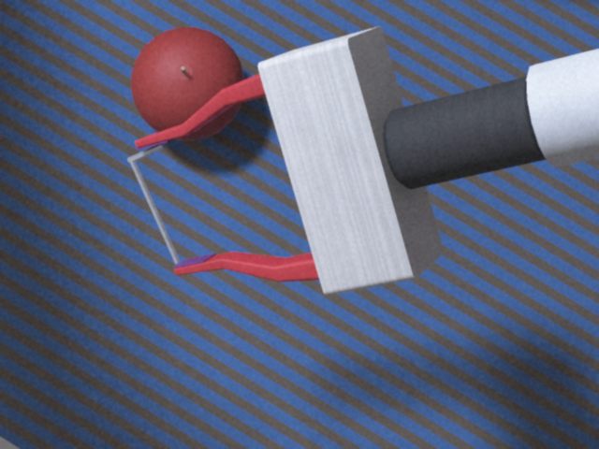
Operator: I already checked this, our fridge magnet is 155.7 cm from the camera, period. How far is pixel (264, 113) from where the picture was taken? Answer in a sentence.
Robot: The camera sees pixel (264, 113) at a depth of 101 cm.
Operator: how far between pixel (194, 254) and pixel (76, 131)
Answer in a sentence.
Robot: The distance from pixel (194, 254) to pixel (76, 131) is 12 cm.
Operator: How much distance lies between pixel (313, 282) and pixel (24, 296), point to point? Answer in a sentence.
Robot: The straight-line distance between pixel (313, 282) and pixel (24, 296) is 19.8 cm.
